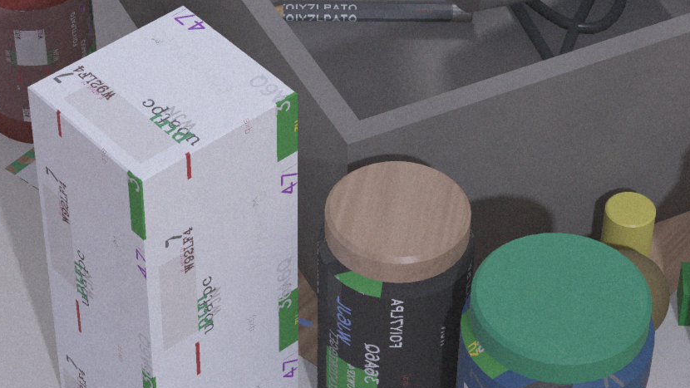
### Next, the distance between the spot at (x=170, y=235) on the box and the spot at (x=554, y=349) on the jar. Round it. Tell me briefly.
~15 cm

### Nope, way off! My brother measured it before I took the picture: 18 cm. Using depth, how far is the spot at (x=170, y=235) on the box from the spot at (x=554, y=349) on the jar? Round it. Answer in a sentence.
That's given as 18 cm.

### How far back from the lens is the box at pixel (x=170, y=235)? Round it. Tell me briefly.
Depth: 99 cm.

